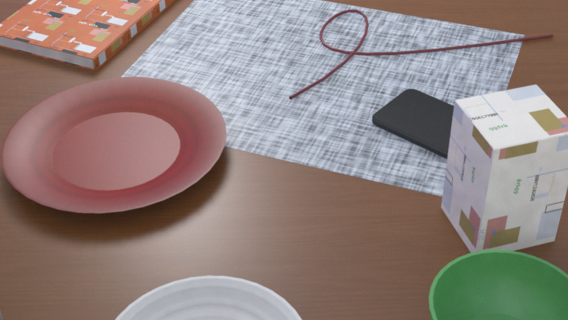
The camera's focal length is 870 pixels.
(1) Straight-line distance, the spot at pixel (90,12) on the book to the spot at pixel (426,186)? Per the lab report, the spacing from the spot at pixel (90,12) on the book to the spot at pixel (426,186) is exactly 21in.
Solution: 21in
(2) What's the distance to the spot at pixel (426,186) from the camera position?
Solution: ~35.8in
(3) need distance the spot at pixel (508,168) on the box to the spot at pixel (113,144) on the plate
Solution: ~17.2in
